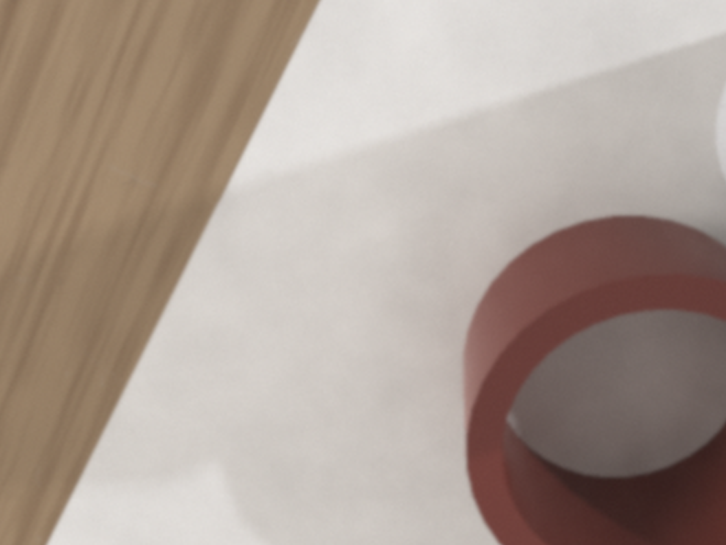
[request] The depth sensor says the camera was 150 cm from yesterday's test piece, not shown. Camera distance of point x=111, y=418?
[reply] 29.5 cm
